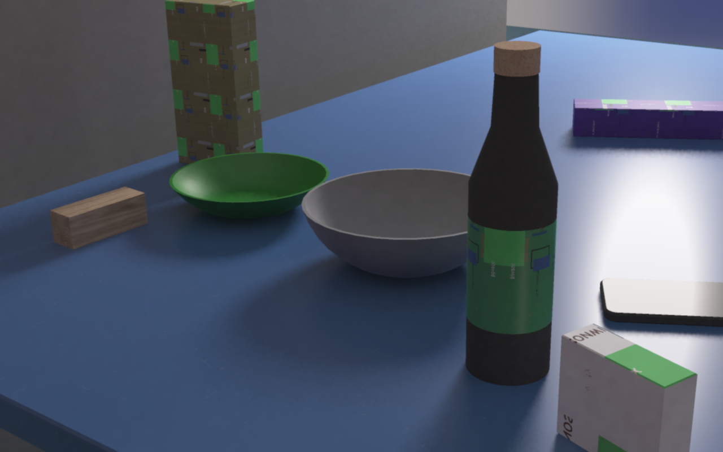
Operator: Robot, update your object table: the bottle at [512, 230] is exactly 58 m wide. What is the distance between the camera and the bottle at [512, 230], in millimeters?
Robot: 683 mm
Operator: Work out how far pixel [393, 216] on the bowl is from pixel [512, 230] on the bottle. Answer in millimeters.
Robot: 317 mm
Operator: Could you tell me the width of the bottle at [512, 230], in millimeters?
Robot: About 58 mm, going by the photo. Is 58 m a typo?
